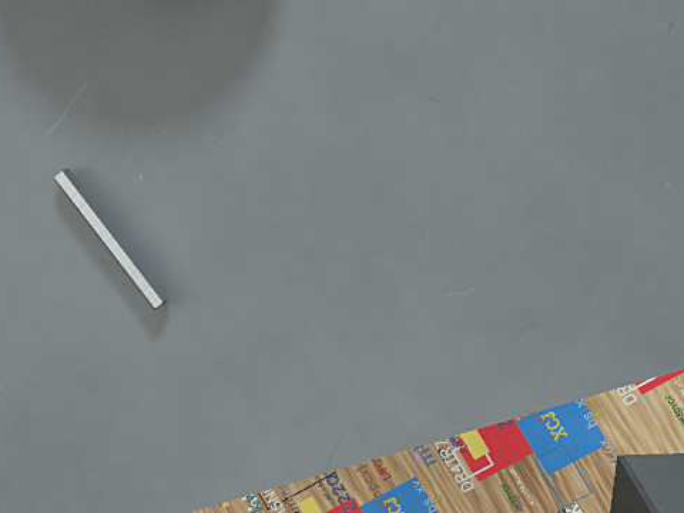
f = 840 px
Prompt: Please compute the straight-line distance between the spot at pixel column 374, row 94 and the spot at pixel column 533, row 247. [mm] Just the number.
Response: 69

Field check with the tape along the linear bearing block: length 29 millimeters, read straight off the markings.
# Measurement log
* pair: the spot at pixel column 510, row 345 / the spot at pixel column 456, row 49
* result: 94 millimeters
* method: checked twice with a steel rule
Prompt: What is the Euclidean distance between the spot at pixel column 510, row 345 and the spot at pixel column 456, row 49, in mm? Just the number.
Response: 94

